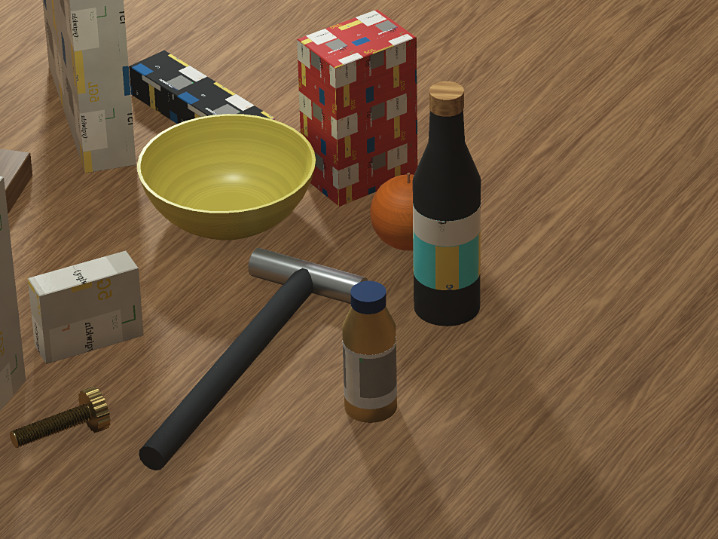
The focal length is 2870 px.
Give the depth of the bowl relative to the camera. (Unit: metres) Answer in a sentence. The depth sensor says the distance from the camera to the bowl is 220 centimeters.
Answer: Seen from the camera, the bowl lies at a depth of 2.2 m.
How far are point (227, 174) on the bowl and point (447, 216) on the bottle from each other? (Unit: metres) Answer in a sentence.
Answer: The segment joining point (227, 174) on the bowl and point (447, 216) on the bottle has a length of 0.26 m.
